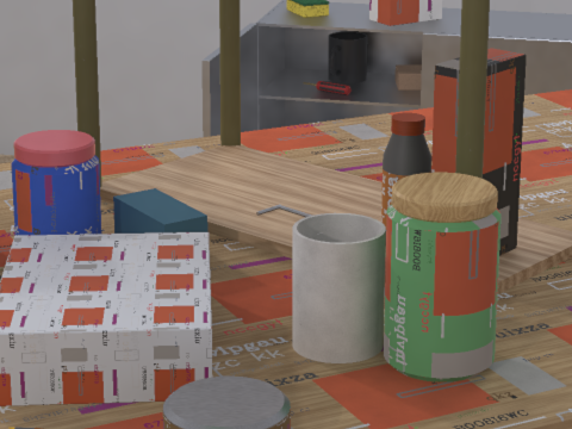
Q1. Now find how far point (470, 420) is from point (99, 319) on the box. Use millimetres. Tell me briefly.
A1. Close to 273 mm.

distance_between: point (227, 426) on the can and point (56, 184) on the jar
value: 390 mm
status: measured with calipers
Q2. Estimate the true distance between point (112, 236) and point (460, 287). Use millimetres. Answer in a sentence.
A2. I get 312 mm.

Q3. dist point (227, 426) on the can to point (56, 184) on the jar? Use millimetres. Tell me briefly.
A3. According to the information above, 390 mm.

